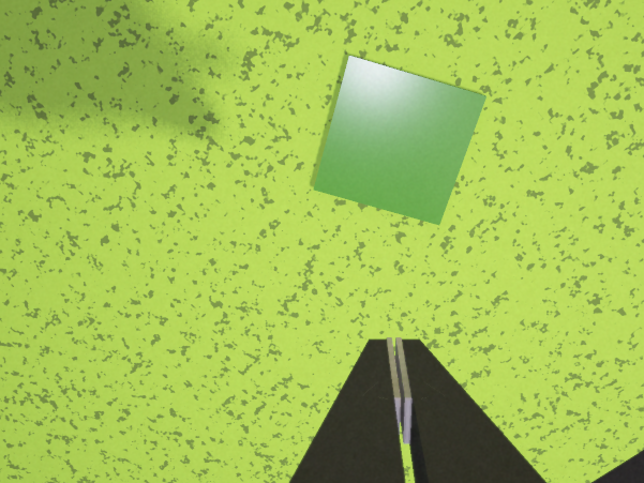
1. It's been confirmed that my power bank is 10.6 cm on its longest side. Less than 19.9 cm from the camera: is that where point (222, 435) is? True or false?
false
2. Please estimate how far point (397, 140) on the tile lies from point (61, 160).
14 cm
